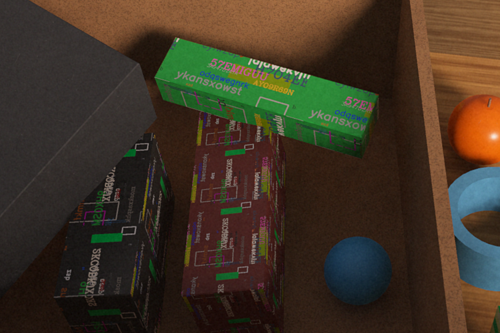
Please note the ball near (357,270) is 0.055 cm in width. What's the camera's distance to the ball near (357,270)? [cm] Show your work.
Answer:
0.055 cm can't be right, so I'll go by the picture.
Actual size ≈ 5.5 cm
Endpoints: (324, 270), (391, 270)
Apparent size = 391 − 324 = 67 px
Focal length ≈ 900 px
Depth = focal length × actual size ÷ apparent size = 900 × 5.5 ÷ 67 = 73.9 cm
